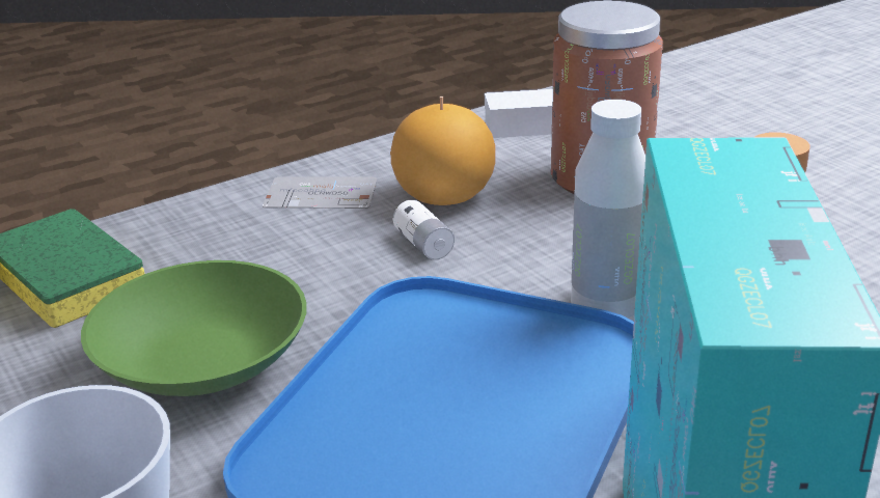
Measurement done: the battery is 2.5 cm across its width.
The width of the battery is 2.5 cm.
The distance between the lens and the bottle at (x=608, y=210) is 68 cm.
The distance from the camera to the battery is 78.9 cm.
